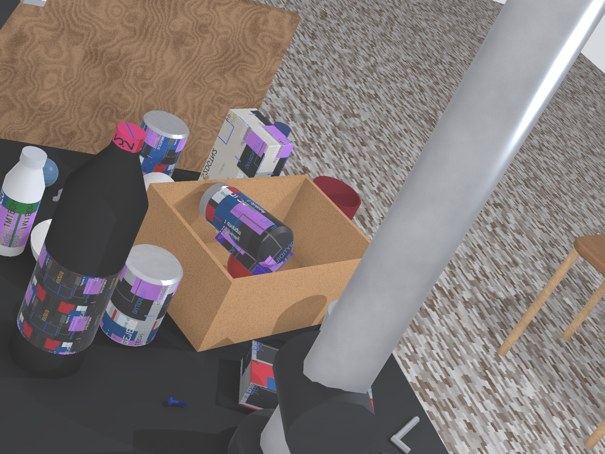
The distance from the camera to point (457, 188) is 32 inches.
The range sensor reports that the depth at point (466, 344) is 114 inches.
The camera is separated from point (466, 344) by 114 inches.
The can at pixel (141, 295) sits 43 inches from the camera.
